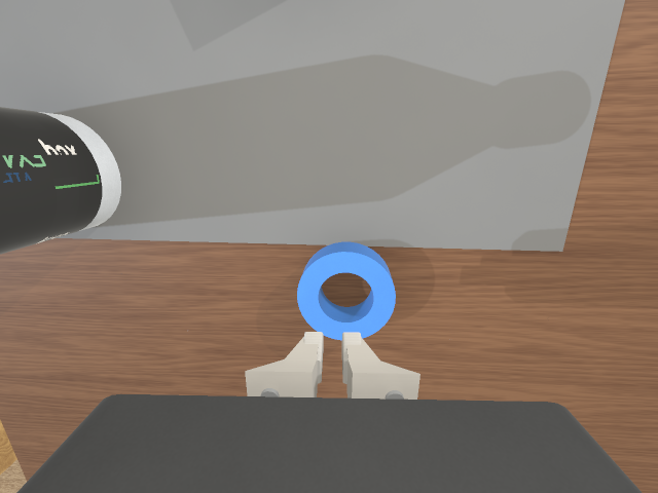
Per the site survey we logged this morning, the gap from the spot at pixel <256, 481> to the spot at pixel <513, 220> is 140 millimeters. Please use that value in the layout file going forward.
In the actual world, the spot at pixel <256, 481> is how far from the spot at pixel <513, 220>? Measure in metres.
0.14 m
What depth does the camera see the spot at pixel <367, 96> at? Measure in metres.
0.127 m
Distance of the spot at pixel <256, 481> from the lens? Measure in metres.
0.045 m
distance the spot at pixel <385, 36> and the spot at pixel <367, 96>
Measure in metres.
0.022 m
